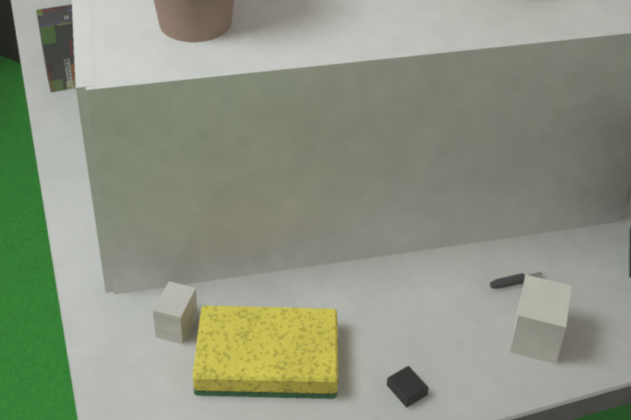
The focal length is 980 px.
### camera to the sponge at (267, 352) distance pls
79 cm.

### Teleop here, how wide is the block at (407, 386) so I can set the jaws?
2.8 cm.

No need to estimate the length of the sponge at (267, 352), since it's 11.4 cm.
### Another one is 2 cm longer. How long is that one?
13.4 cm.

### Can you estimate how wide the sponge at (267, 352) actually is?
7.5 cm.

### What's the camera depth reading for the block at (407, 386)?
78.7 cm.

